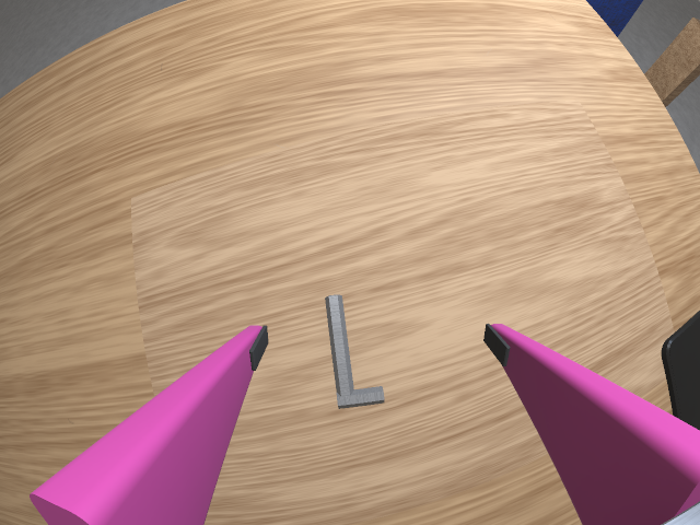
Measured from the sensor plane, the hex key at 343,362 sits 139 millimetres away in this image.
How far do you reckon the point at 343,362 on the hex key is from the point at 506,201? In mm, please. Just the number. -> 110
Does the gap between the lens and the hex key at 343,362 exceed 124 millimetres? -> yes
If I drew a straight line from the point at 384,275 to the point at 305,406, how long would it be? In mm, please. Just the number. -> 67
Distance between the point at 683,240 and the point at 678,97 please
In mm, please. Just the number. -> 1674
